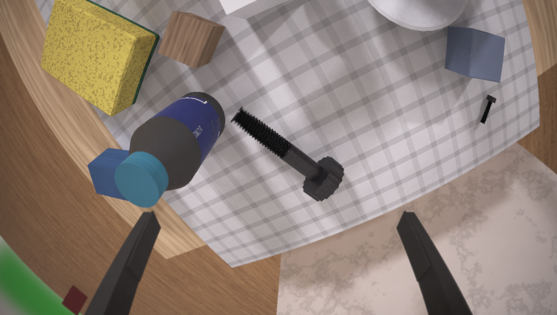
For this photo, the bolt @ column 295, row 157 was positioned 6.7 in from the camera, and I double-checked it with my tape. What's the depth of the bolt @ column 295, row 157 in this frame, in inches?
According to the information above, 6.7 in.
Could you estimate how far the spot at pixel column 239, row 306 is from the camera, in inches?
52 in from the camera.
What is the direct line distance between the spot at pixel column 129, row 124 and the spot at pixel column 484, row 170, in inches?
Straight line: 23.6 in.
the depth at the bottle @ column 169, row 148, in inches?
4.5 in from the camera.
